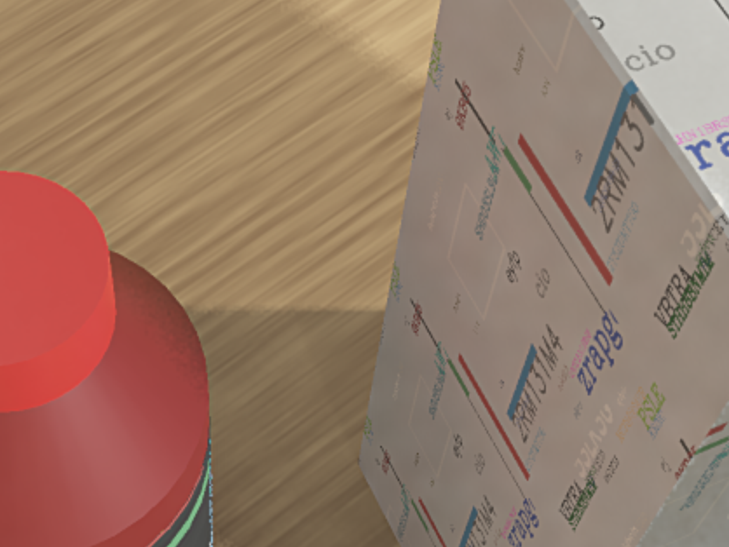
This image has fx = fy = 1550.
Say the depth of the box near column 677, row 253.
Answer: Estimated at 16 cm.
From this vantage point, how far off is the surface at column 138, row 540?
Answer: It's about 23 cm away.
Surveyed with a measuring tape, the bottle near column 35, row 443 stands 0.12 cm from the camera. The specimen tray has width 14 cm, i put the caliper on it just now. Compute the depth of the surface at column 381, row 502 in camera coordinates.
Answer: It's 31 cm away.
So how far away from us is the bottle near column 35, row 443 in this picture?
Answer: About 21 cm, going by the photo. Is 0.12 cm a typo?
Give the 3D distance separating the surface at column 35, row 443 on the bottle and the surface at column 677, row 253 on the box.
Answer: My estimate is 9 cm.
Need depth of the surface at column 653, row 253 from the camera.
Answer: Roughly 17 cm.
